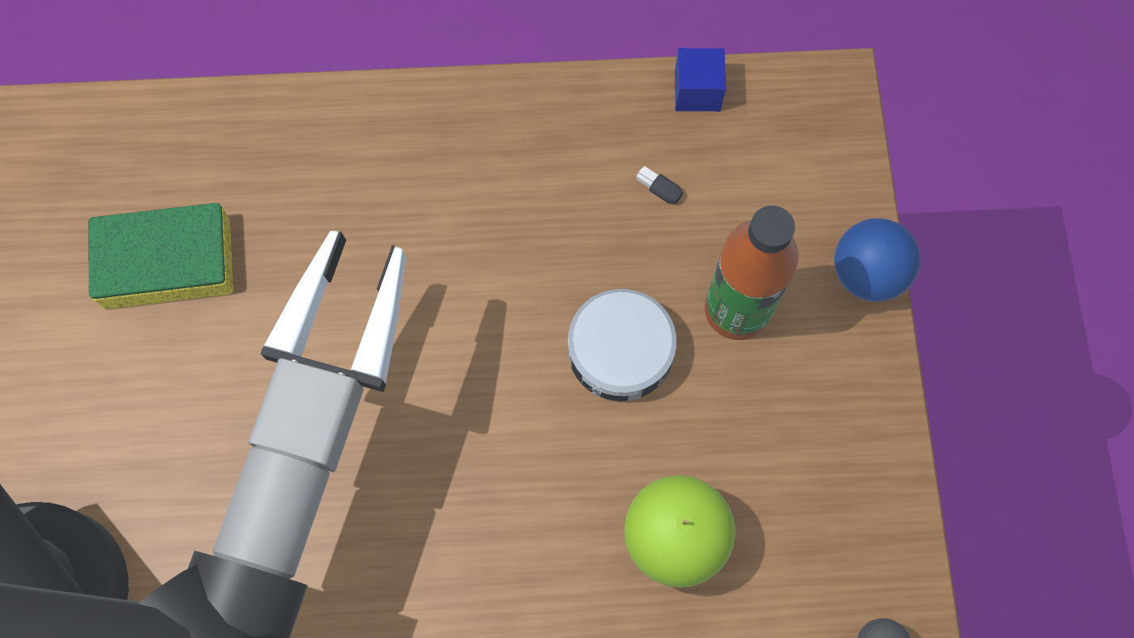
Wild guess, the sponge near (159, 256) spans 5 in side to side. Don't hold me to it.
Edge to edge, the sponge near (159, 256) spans 3 in.
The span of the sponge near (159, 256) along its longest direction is 4 in.
